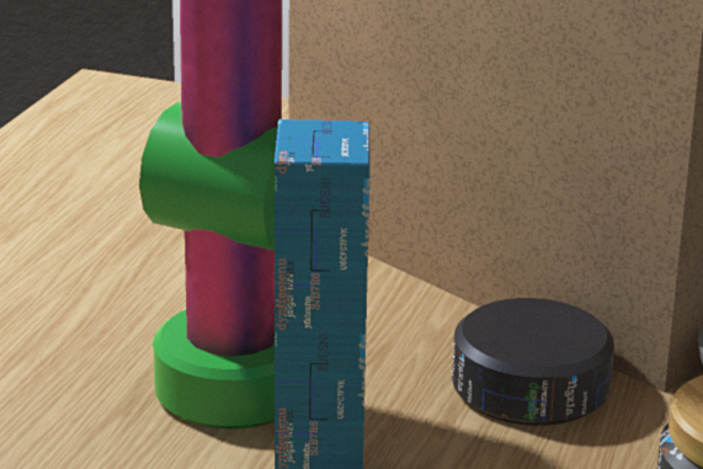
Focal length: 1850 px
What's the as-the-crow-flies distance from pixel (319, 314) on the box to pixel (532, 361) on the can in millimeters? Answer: 166 mm.
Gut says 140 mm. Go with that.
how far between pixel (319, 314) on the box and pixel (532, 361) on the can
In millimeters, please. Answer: 166 mm.
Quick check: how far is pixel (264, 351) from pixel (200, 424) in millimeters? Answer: 49 mm.
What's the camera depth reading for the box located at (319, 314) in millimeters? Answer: 824 mm.
